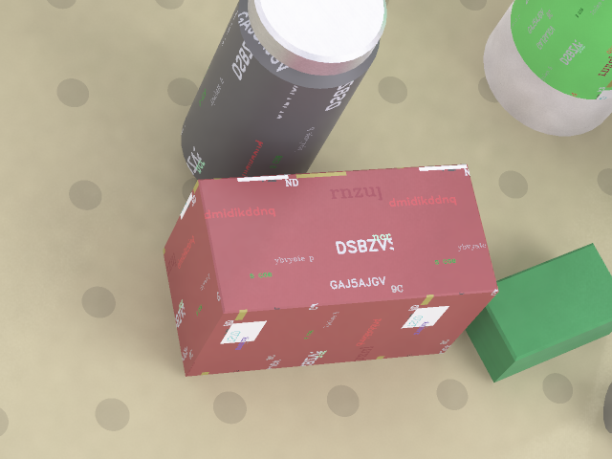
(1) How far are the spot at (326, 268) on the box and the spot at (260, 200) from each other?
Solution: ~4.2 centimetres
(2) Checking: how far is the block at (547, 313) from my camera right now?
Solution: ~94.6 centimetres
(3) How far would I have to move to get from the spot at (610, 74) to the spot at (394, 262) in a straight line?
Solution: ~17 centimetres
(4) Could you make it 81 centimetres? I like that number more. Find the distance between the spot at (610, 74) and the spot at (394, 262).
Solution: ~17 centimetres
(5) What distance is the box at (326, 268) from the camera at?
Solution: ~87.1 centimetres
